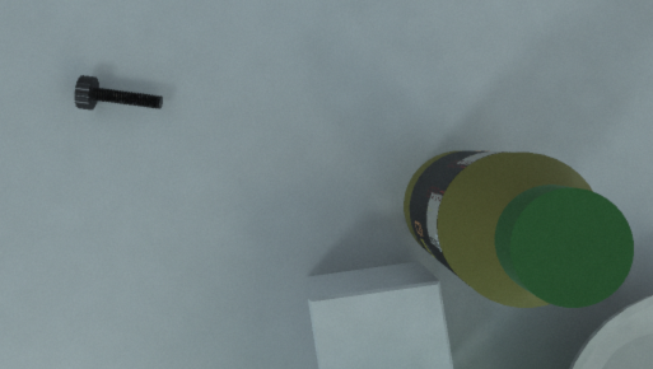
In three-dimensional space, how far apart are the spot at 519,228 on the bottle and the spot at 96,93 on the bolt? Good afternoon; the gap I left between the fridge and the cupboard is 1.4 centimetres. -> ~17.9 centimetres
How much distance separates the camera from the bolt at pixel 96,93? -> ~26.2 centimetres
